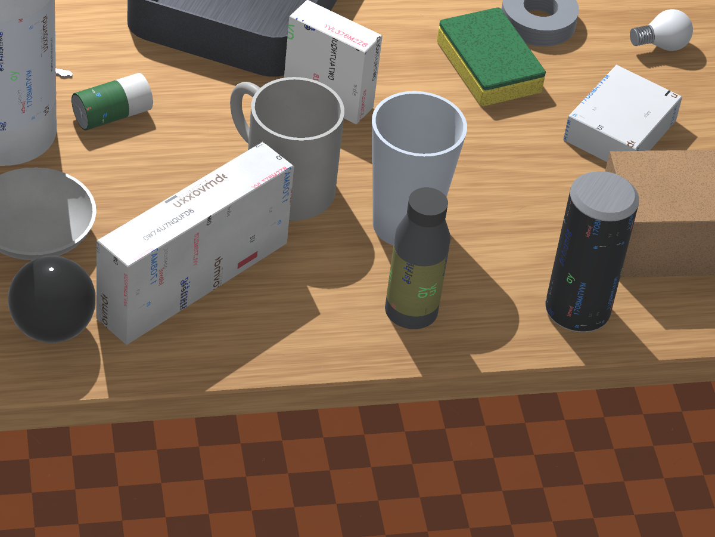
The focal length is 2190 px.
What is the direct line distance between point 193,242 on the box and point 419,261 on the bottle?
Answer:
0.17 metres
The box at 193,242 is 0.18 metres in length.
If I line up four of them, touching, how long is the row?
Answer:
0.72 metres
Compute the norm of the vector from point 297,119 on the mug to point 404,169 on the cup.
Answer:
0.14 metres
